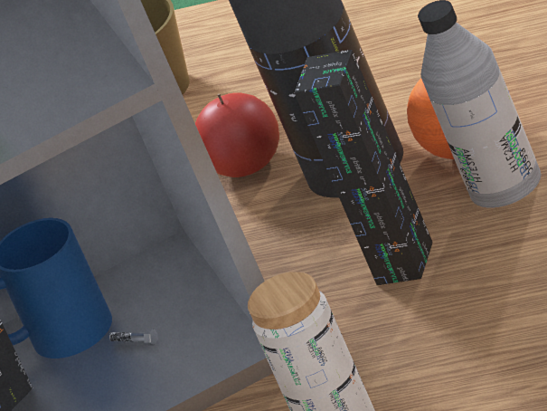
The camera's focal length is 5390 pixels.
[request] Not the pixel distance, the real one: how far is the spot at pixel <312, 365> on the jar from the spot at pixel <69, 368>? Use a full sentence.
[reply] The spot at pixel <312, 365> on the jar and the spot at pixel <69, 368> are 0.33 meters apart.
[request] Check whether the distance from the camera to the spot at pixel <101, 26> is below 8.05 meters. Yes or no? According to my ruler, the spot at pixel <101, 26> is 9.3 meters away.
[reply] no
